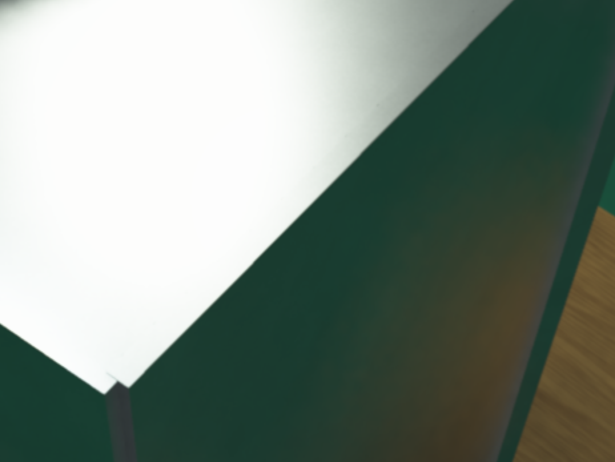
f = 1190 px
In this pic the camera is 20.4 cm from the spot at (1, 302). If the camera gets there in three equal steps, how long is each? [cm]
6.8
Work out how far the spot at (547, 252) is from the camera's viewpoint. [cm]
44.1
